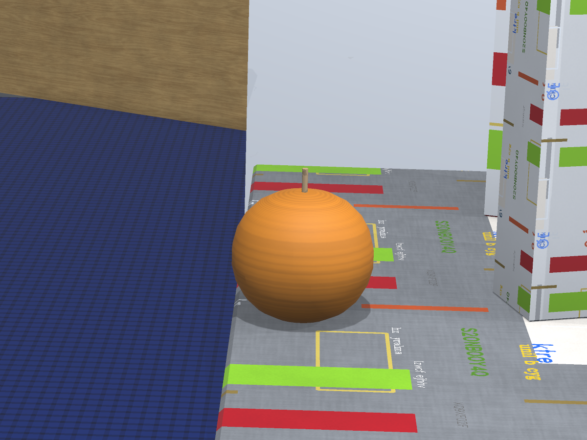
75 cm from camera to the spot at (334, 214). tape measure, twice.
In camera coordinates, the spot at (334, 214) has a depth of 75 cm.
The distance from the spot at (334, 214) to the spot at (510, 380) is 10.4 cm.
